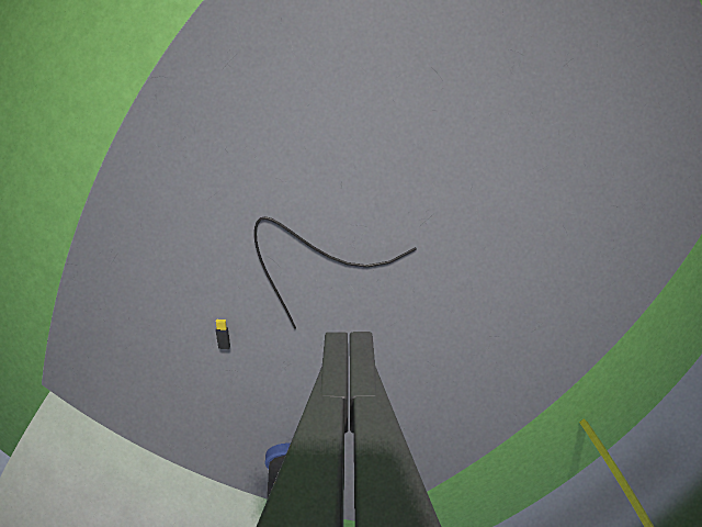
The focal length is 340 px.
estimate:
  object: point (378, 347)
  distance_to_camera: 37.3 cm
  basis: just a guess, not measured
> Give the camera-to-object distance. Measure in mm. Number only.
417
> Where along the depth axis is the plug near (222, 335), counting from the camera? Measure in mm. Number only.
377
